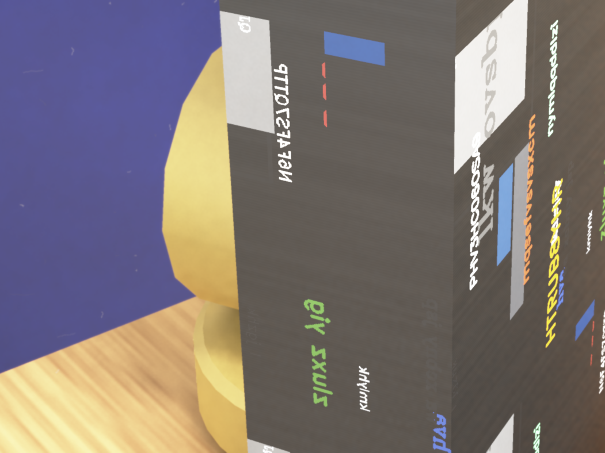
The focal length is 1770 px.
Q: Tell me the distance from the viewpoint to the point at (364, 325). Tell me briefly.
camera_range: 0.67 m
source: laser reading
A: According to the information above, 0.67 m.
